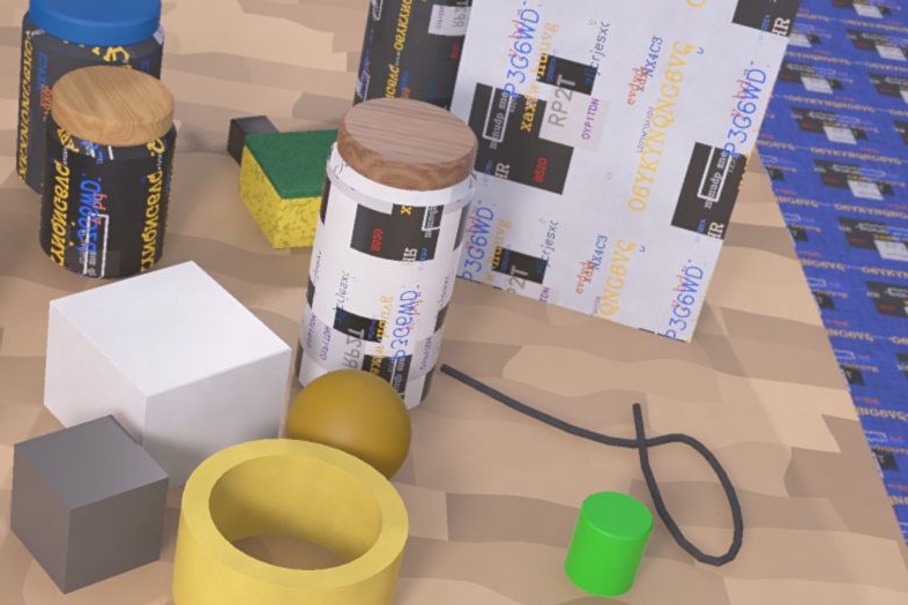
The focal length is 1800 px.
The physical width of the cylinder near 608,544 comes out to 3.3 centimetres.
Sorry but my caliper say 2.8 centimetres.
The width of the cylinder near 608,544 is 2.8 centimetres.
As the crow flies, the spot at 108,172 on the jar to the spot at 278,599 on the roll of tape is 25 centimetres.
